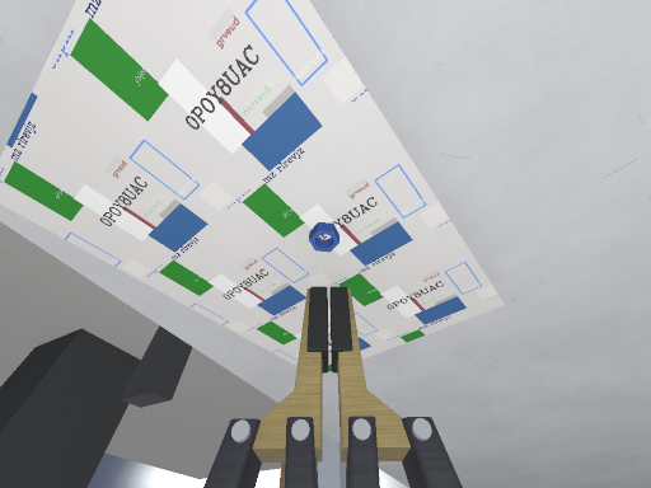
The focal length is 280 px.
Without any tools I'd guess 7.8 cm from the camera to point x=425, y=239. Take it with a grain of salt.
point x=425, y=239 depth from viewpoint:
10.5 cm.
